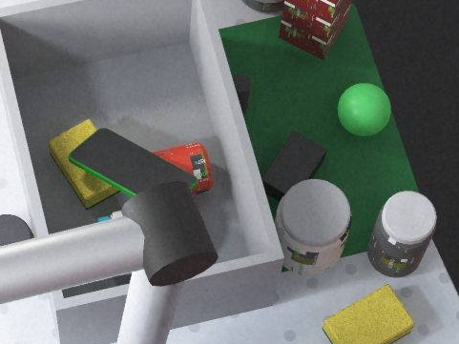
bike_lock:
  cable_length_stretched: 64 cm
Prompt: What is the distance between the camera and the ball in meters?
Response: 2.07 m

